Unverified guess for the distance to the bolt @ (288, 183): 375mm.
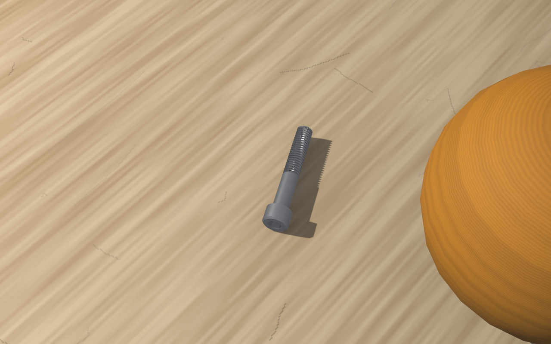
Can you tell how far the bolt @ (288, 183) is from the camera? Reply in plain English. That's 263mm.
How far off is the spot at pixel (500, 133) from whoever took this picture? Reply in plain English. It's 200mm away.
